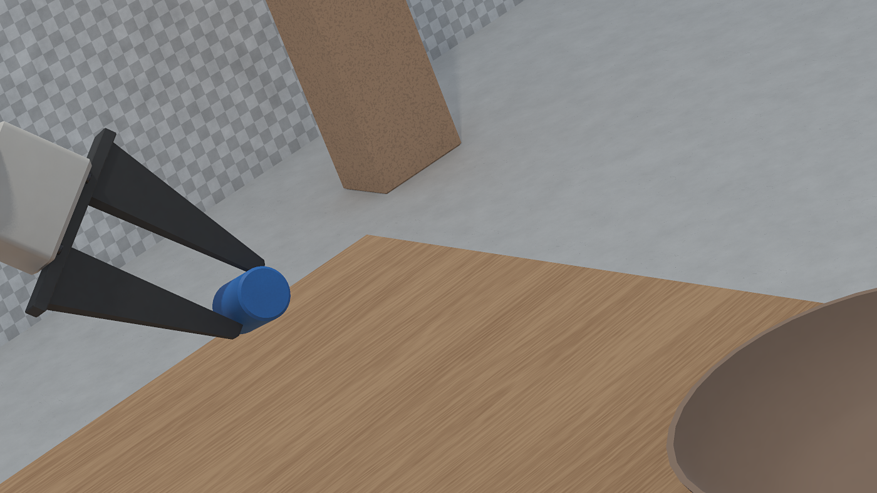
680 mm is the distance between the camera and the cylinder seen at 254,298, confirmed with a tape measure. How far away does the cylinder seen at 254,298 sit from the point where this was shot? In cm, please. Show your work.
Depth ≈ 68.0 cm (your figure)
So the depth is 68.0 cm.
